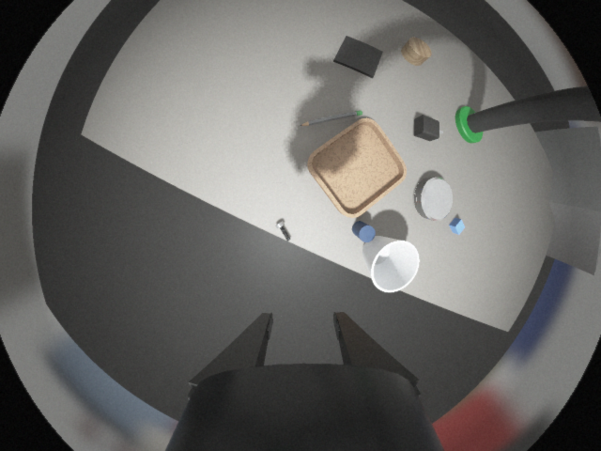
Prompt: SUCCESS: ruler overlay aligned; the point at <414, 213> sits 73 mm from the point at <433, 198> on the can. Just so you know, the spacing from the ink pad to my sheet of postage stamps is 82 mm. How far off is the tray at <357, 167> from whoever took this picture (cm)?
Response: 46.4 cm from the camera.

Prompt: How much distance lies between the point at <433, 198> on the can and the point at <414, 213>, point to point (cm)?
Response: I get 7.3 cm.

